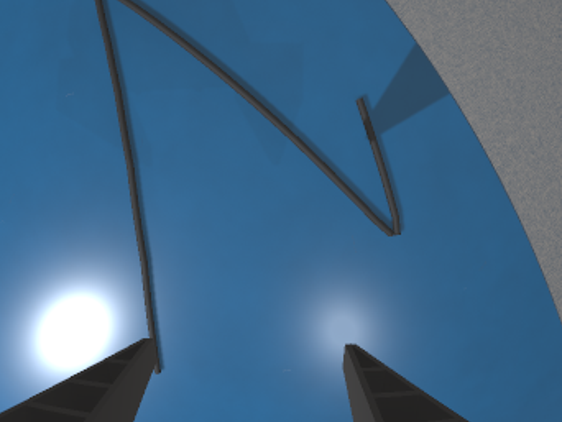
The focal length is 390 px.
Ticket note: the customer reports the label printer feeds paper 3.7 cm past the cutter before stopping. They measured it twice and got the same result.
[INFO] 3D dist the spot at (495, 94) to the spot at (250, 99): 114 cm.
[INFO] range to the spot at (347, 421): 27 cm.
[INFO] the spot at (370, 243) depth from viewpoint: 24 cm.
